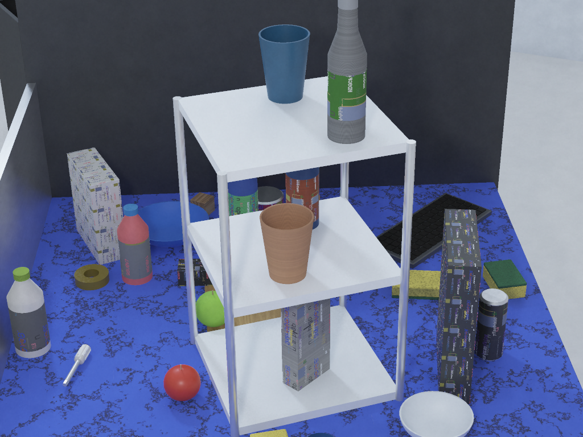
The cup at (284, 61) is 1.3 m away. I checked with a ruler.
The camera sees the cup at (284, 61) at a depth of 1.3 m.
